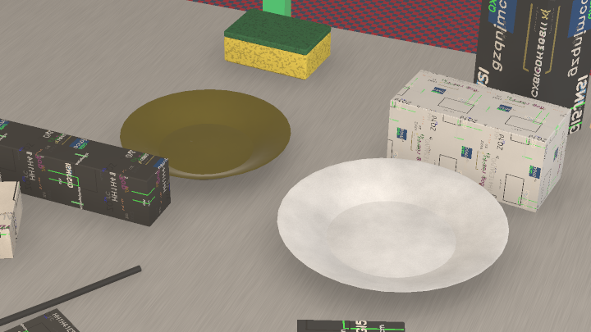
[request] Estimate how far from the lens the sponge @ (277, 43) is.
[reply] approximately 121.2 centimetres
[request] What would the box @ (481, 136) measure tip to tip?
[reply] approximately 14.8 centimetres
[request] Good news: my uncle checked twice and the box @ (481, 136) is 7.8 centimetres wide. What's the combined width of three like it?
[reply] 23.4 centimetres
